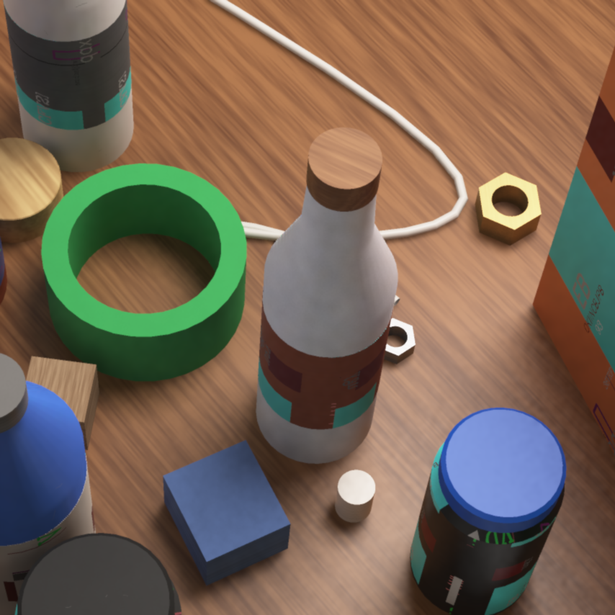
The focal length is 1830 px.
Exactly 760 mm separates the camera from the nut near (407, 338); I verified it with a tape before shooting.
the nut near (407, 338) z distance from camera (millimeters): 760
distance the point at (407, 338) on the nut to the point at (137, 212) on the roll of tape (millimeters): 125
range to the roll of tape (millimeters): 763
